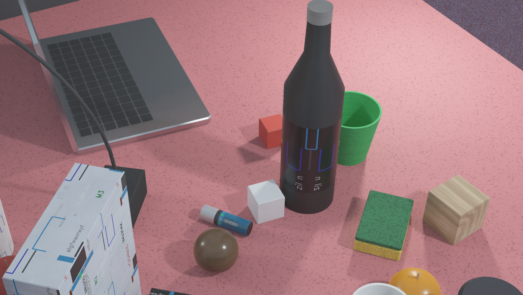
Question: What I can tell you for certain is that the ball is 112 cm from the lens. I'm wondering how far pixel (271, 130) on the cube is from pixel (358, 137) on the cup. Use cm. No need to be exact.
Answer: 16 cm

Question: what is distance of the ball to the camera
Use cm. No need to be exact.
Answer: 112 cm

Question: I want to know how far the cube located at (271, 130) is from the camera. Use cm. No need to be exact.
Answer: 136 cm

